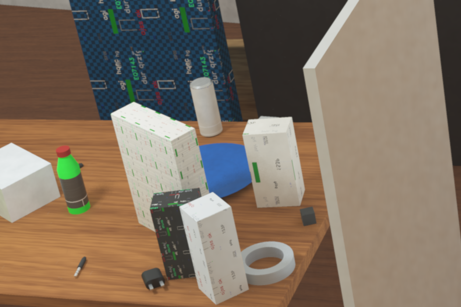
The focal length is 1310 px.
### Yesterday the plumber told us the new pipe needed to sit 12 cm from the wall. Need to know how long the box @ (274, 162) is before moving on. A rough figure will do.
19 cm.

